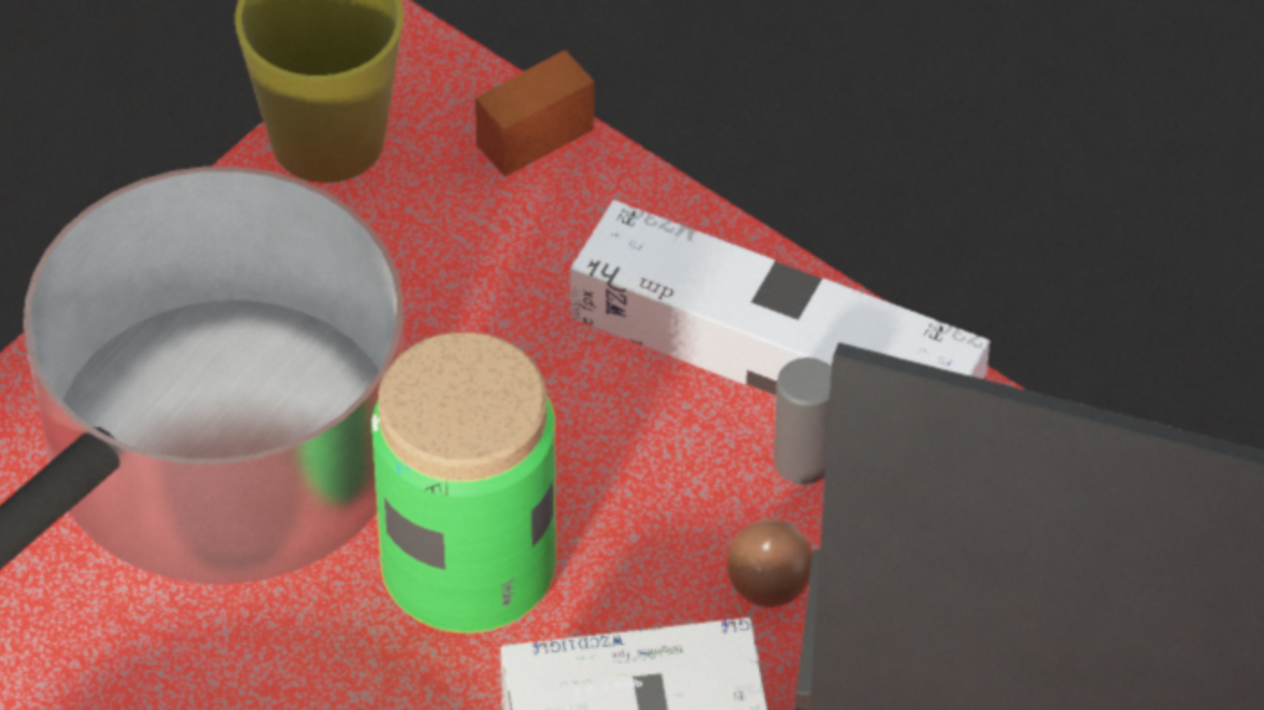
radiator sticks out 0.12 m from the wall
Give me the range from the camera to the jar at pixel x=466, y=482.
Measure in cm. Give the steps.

Actual size ≈ 7.8 cm
Edges: (375, 482), (554, 482)
Size in pixels = 554 - 375 = 179 px
Focal length ≈ 4980 px
Distance from the camera = focal length * actual size / size in pixels = 4980 * 7.8 / 179 = 217.0 cm
